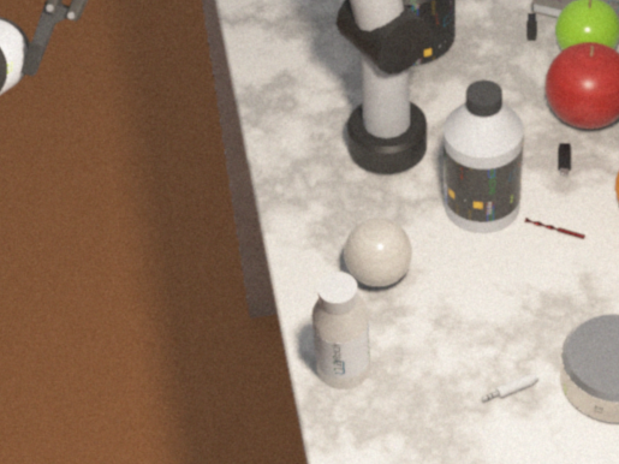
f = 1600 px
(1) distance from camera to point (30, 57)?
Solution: 43 inches.
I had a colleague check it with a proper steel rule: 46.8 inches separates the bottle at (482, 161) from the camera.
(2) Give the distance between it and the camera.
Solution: The camera is 46.8 inches from the bottle at (482, 161).
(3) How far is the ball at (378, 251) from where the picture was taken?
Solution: It's 46.7 inches away.
